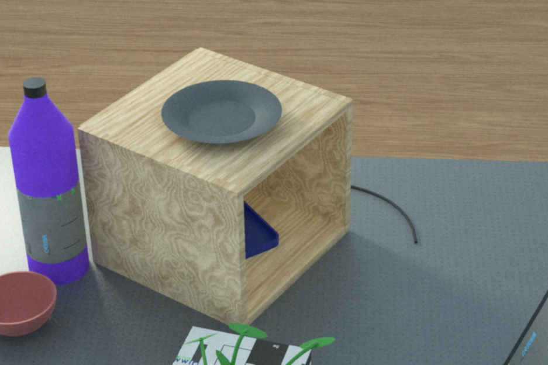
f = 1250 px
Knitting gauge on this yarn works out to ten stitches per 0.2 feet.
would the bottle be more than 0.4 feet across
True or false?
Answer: False.
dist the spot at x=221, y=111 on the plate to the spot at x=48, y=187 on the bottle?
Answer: Roughly 0.8 feet in a straight line.
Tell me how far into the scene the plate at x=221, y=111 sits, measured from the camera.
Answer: 5.7 feet, roughly.
